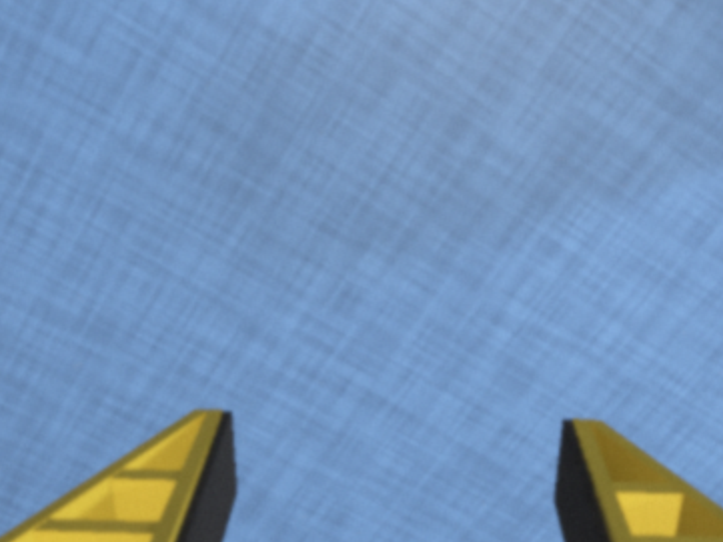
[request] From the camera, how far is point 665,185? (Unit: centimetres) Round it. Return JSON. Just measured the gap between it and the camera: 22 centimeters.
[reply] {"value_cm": 22}
